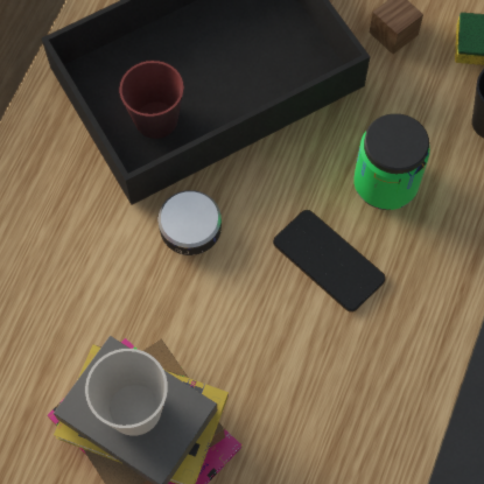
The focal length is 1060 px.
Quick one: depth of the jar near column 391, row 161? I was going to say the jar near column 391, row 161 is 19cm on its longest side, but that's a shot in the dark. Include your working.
Physical span ≈ 13.4 cm
Endpoints: (375, 207), (406, 115)
Span in the image = √((406 − 375)² + (207 − 115)²) = 97 px
Distance from the camera = focal length × physical span ÷ span in the image = 1060 × 13.4 ÷ 97 = 146.4 cm
